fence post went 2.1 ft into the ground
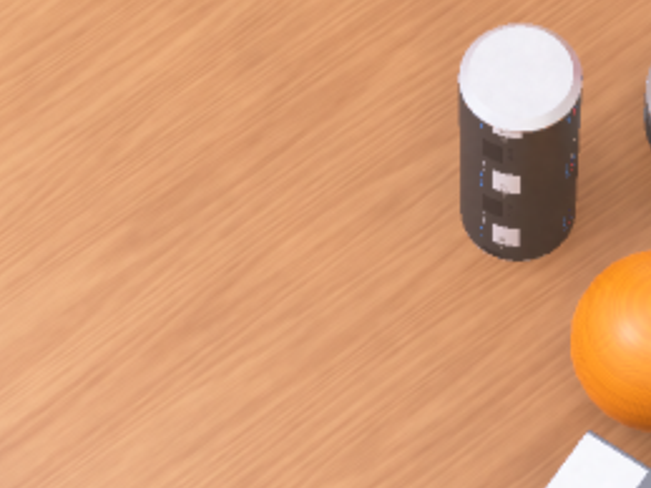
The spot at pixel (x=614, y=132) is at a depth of 5.6 ft.
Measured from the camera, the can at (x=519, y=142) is 5.2 ft away.
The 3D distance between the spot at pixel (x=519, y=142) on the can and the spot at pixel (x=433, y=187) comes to 0.4 ft.
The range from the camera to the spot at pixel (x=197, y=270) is 5.5 ft.
